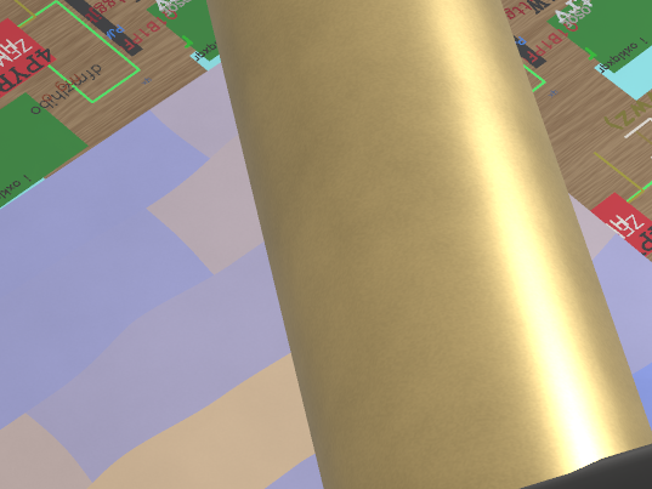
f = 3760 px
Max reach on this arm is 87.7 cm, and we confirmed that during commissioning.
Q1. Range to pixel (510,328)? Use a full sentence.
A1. The range from the camera to pixel (510,328) is 74.4 cm.

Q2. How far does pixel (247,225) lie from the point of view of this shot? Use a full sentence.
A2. The distance between the lens and pixel (247,225) is 134.2 cm.

